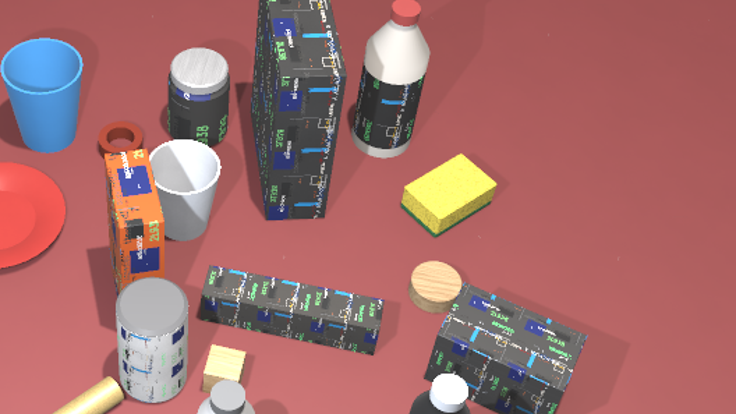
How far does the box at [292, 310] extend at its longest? Approximately 17.6 centimetres
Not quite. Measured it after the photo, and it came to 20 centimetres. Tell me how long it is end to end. 20 centimetres
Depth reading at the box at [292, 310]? Approximately 131.3 centimetres
